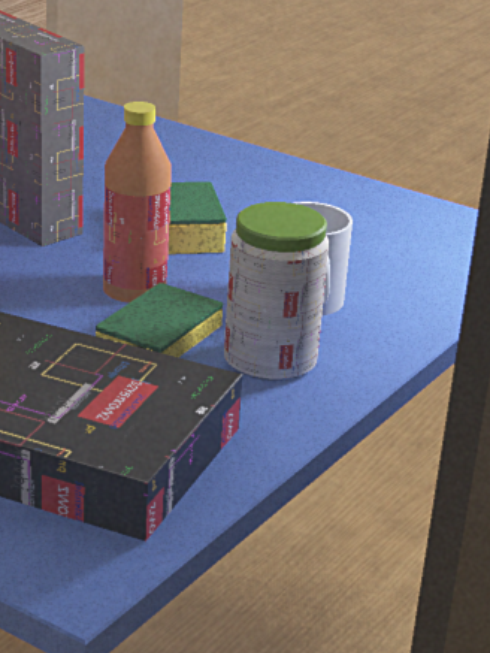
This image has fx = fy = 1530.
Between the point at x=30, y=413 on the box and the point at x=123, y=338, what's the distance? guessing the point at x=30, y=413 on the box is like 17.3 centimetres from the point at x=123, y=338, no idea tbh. approximately 20.6 centimetres
